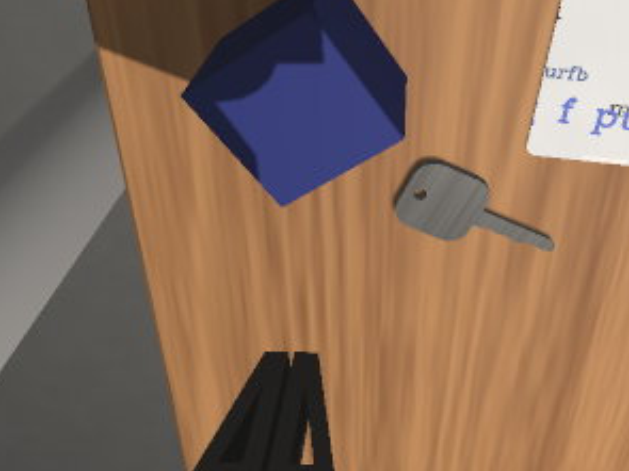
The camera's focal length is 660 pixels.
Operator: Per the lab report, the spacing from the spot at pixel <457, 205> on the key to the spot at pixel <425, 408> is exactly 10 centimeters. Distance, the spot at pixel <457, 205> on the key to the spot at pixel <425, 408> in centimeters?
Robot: A string stretched from the spot at pixel <457, 205> on the key to the spot at pixel <425, 408> would measure 10 cm.
